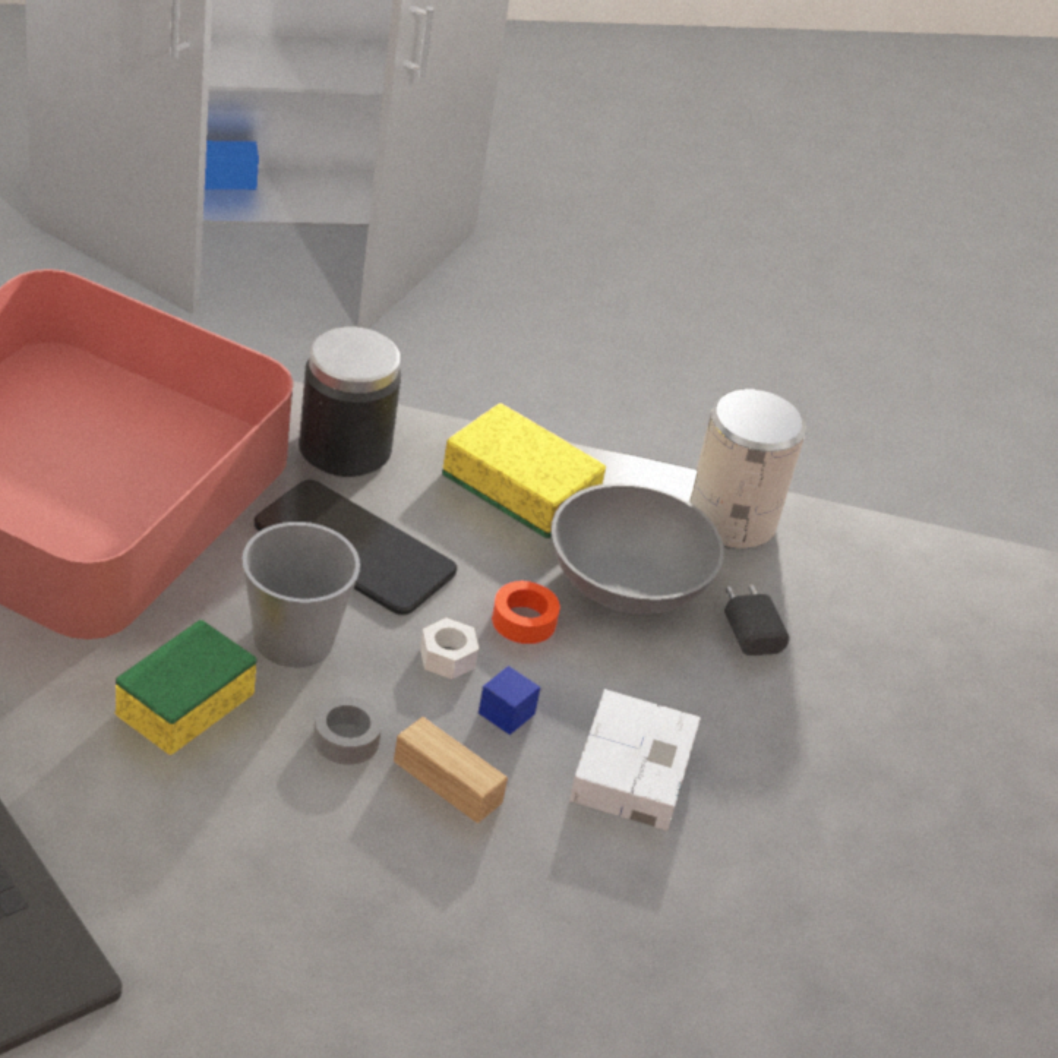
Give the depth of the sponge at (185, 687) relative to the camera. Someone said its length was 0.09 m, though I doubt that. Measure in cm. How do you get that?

Physical size ≈ 9.7 cm
Opposite edges: (131, 725), (239, 645)
Size in the image = √((239 − 131)² + (725 − 645)²) = 134 px
Focal length ≈ 2100 px
Depth = focal length × physical size ÷ size in the image = 2100 × 9.7 ÷ 134 = 152.0 cm
